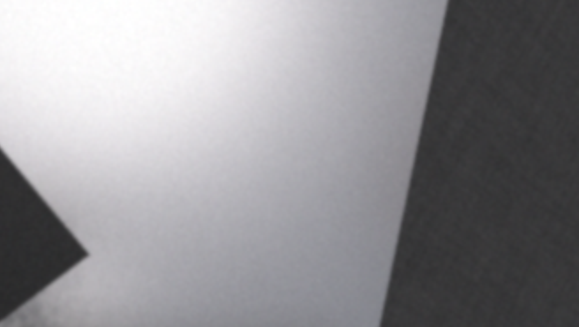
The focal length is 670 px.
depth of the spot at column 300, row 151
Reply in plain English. 147 millimetres.
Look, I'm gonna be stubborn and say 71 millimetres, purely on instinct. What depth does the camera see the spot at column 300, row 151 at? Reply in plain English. The camera is 147 millimetres from the spot at column 300, row 151.
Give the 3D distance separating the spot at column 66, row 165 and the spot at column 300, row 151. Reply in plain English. I'd say 48 millimetres.
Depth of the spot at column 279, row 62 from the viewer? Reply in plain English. About 147 millimetres from the camera.
